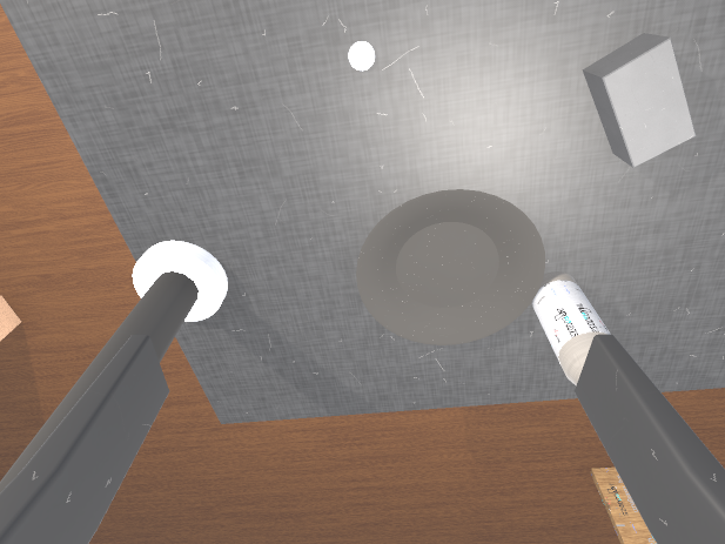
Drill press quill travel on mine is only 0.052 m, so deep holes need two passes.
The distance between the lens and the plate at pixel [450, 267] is 0.42 m.
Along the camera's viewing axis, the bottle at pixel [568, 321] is 0.366 m out.
